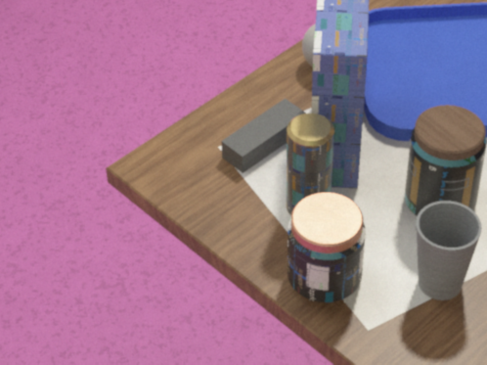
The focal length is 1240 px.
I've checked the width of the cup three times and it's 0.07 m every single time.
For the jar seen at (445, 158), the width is 0.09 m.
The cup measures 0.07 m across.
